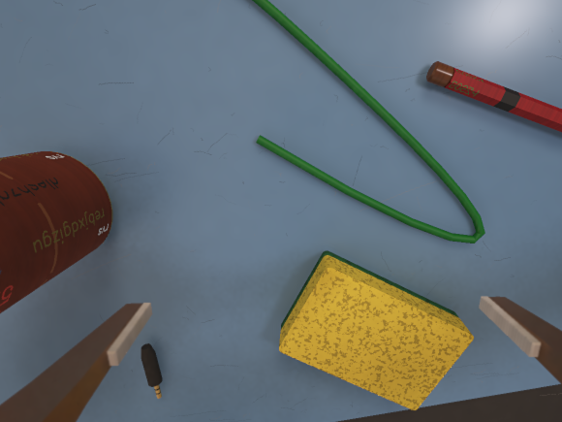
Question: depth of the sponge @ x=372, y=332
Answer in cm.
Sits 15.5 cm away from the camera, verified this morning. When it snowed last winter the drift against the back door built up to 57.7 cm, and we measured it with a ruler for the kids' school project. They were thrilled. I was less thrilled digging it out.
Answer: 15.5 cm

